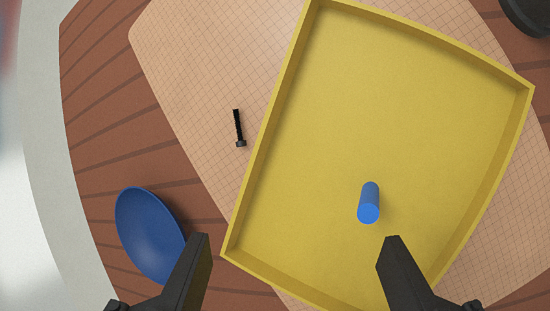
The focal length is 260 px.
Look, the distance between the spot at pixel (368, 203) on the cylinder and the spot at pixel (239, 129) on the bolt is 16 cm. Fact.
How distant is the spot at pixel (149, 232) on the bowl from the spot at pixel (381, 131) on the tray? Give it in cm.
37

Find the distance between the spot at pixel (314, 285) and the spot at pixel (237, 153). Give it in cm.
18

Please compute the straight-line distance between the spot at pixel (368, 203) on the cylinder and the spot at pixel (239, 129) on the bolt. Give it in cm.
16

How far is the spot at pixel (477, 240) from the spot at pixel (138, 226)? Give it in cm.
48

